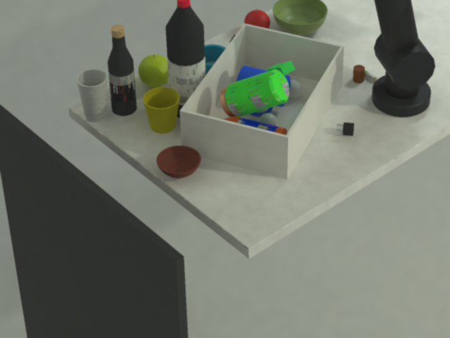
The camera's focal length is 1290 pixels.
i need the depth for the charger about 3.01 metres
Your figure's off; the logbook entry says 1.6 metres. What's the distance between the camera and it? 1.6 metres
